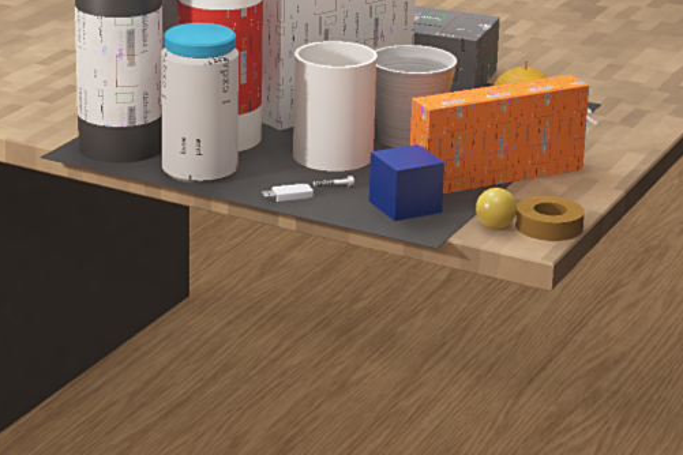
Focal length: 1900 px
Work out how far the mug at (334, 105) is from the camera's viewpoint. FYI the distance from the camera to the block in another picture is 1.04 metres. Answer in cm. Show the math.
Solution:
Actual span ≈ 13.9 cm
Edge pixels: (333, 170), (336, 41)
Span in the image = √((336 − 333)² + (170 − 41)²) = 129 px
Distance from the camera = focal length × actual span ÷ span in the image = 1900 × 13.9 ÷ 129 = 204.7 cm
